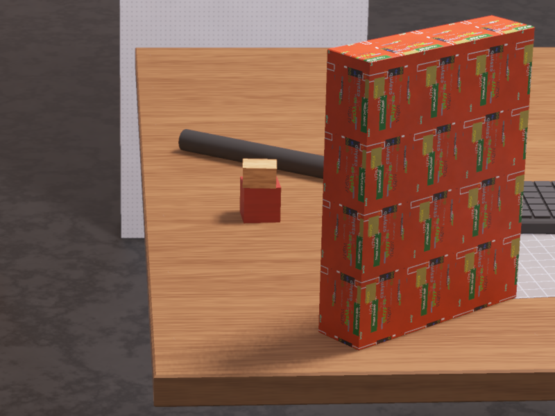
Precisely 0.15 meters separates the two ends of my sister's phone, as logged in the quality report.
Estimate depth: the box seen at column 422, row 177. 1.66 meters
